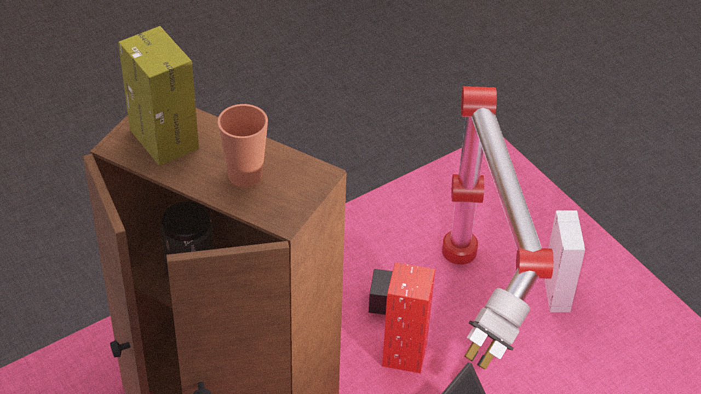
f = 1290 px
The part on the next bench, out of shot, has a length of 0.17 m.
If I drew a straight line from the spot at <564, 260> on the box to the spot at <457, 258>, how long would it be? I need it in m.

0.25

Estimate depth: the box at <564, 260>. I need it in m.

2.33

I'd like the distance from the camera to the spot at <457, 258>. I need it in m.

2.5

